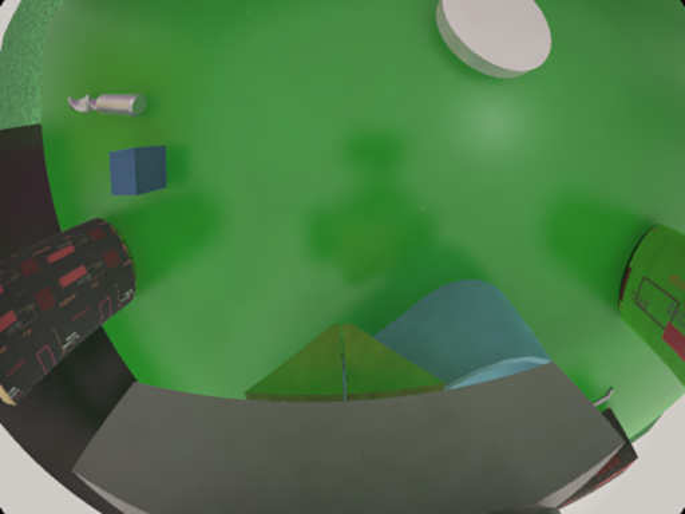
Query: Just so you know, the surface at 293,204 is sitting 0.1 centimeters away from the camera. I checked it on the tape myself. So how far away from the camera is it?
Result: I think there's been a mix-up: it looks like 11 centimeters, not 0.1 centimeters.
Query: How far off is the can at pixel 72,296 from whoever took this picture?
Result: I'd estimate 8.4 centimeters.
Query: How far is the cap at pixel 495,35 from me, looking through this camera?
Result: It's roughly 6.2 centimeters from the lens.
